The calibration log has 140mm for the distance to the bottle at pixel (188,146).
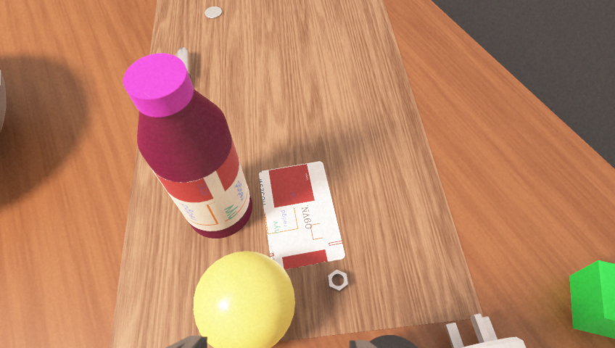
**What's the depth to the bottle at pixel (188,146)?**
140mm

